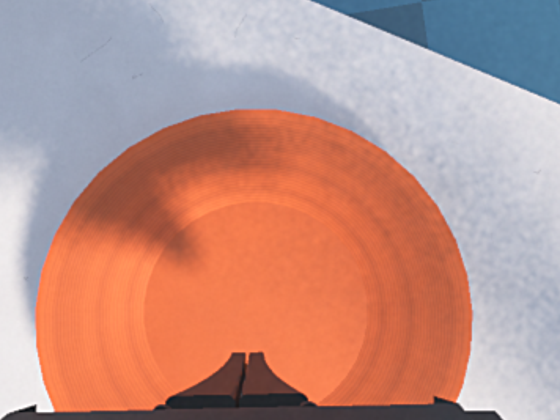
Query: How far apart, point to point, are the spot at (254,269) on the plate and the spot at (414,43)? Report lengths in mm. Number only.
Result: 116
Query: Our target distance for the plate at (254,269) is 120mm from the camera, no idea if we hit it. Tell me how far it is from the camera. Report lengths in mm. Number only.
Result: 197
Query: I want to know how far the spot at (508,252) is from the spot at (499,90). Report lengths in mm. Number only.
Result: 69
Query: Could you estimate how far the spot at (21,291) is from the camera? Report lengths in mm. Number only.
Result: 199
